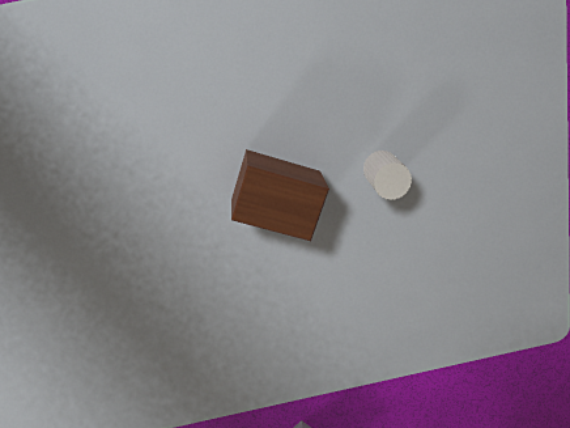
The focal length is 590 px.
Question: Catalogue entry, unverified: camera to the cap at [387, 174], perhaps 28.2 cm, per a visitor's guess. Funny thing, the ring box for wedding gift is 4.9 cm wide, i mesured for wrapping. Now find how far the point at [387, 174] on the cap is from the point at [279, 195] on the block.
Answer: Roughly 5.8 cm.

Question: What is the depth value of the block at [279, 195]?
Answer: Roughly 29.9 cm.

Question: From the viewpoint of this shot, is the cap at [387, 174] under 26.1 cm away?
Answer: No.

